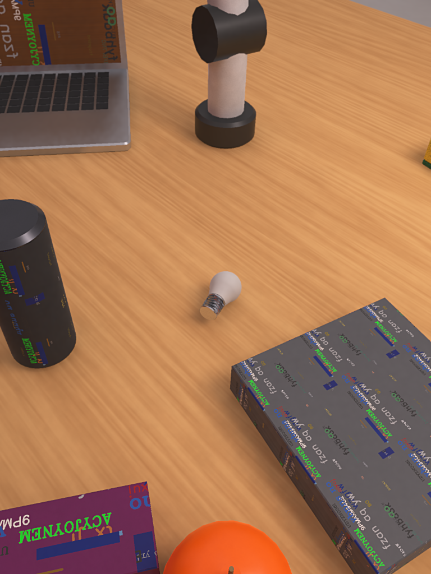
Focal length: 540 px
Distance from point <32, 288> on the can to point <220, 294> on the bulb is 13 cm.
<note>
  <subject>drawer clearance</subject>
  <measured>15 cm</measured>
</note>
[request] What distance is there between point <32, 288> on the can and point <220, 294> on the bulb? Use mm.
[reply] Going straight from point <32, 288> on the can to point <220, 294> on the bulb covers 130 mm.
